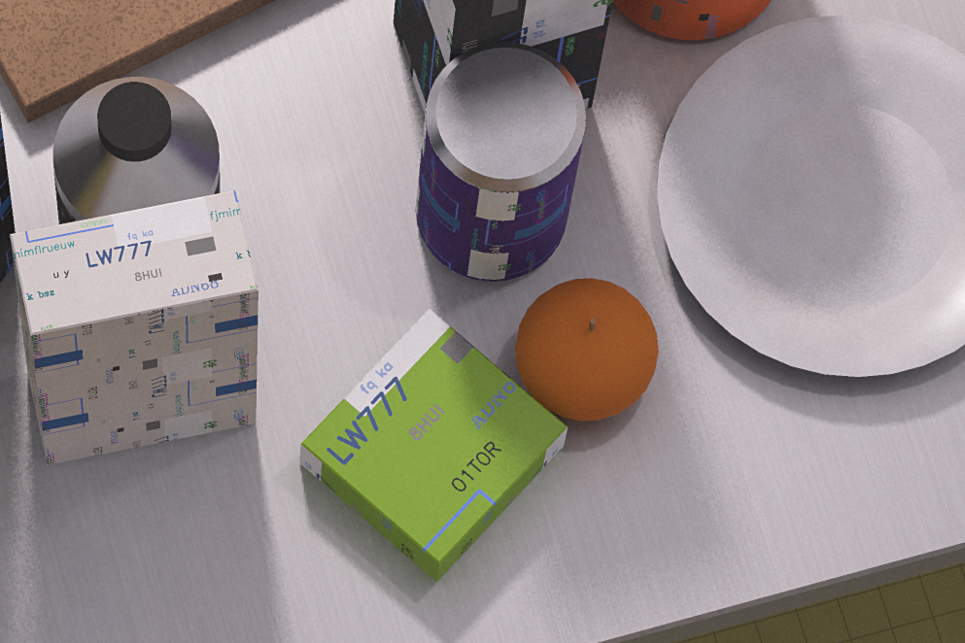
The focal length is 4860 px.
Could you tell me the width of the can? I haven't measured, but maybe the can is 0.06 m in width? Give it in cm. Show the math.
Depth: about 200.4 cm
Edges: (421, 153), (576, 170)
Span in the image = sqrt((576 - 421)^2 + (170 - 153)^2) = 156 px
Physical span = depth * span in the image / focal length = 200.4 * 156 / 4860 = 6.4 cm
